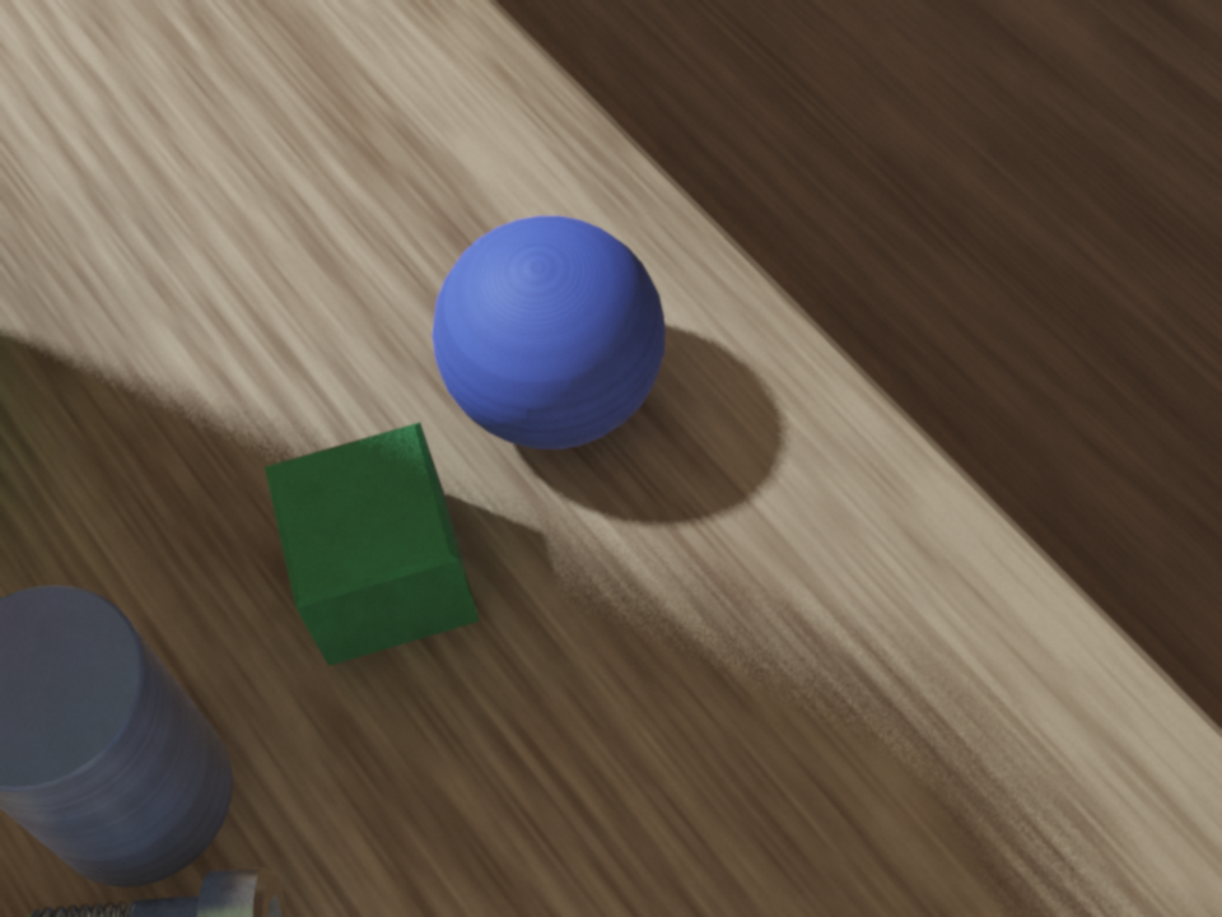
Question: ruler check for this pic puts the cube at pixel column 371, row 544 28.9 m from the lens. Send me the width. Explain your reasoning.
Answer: 28.9 m can't be right, so I'll go by the picture.
Distance from the camera ≈ 28.9 cm
Endpoints: (287, 568), (451, 521)
Size in the image = √((451 − 287)² + (568 − 521)²) = 171 px
Focal length ≈ 1830 px
Real size = distance from the camera × size in the image ÷ focal length = 28.9 × 171 ÷ 1830 = 2.7 cm
